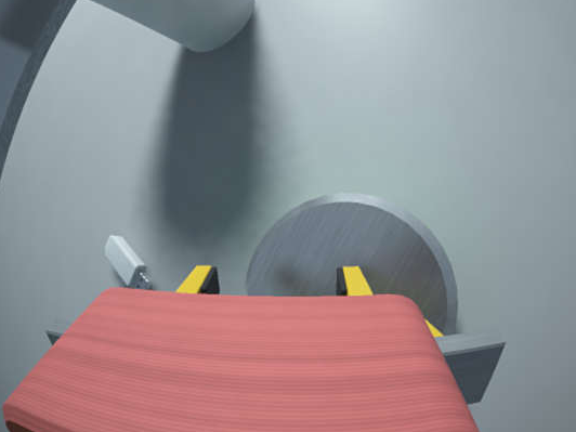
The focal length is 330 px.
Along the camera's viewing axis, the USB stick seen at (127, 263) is 199mm out.
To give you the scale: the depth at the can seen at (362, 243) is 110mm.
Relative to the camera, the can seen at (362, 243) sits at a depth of 110mm.
